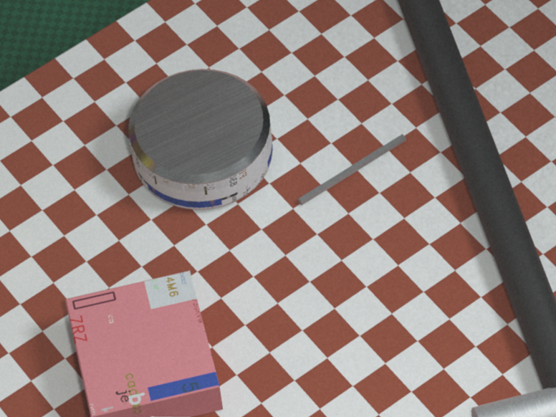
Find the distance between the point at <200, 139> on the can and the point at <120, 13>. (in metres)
1.28 meters
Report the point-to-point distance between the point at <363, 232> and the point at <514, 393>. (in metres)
0.14 meters
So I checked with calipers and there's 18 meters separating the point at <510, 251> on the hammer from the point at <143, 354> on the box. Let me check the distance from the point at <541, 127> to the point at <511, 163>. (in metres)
0.03 meters
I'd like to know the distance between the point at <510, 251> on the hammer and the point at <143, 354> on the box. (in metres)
About 0.22 meters, going by the photo. Is 18 meters a typo?
